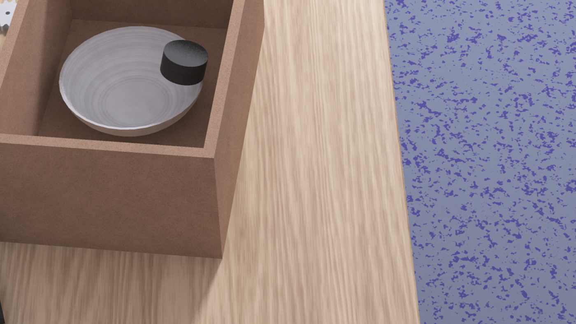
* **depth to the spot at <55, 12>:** 1.99 m
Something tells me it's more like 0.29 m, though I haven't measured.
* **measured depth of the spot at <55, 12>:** 1.99 m
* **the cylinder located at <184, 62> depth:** 1.9 m
